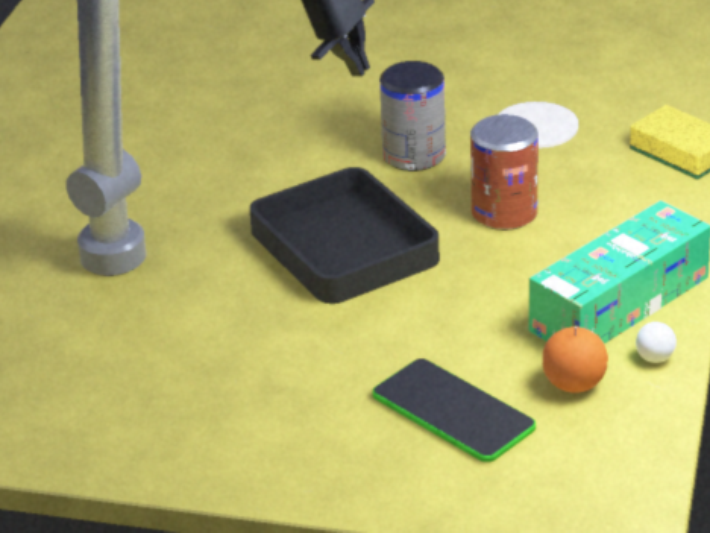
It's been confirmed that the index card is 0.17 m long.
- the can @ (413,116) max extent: 0.13 m.
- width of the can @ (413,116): 0.07 m.
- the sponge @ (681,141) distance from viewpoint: 2.33 m.
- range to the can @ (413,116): 2.31 m.
